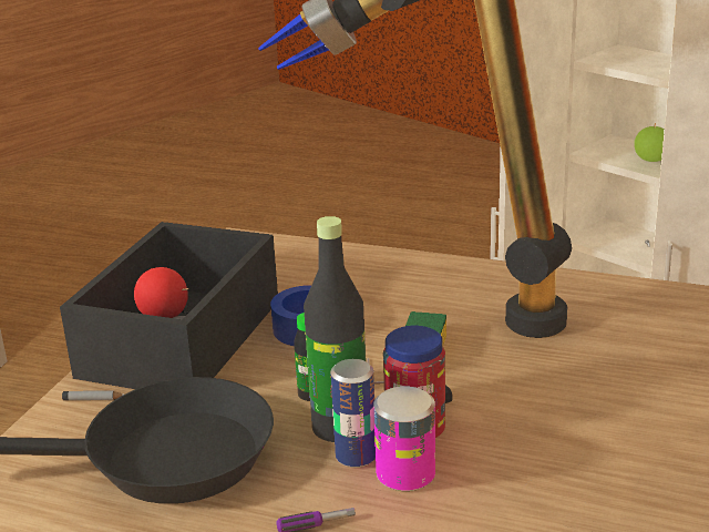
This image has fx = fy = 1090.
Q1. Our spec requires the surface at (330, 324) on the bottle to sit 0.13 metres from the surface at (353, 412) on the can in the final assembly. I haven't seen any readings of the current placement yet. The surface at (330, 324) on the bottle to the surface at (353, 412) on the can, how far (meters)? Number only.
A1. 0.11

